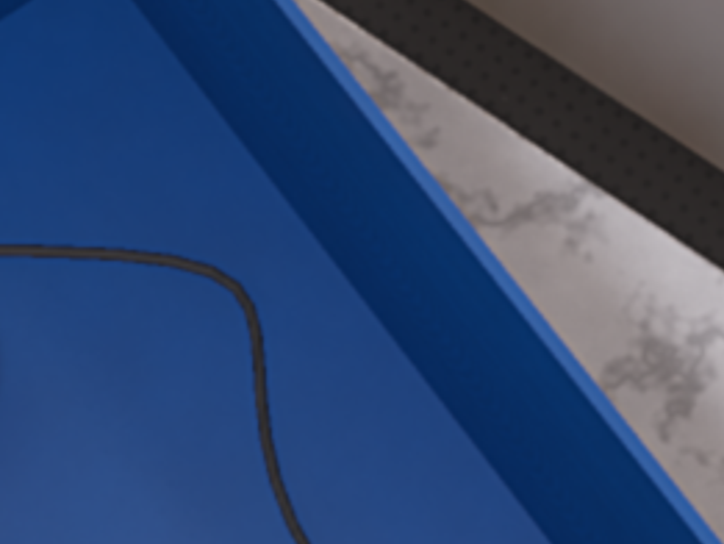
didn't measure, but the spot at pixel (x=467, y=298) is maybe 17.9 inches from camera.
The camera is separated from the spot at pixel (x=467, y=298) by 43.5 inches.
